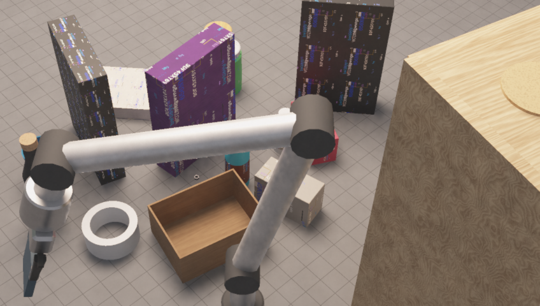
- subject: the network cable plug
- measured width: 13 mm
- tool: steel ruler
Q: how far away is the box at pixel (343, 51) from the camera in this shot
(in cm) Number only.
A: 156.4
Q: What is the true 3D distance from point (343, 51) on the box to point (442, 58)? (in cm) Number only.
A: 67.8
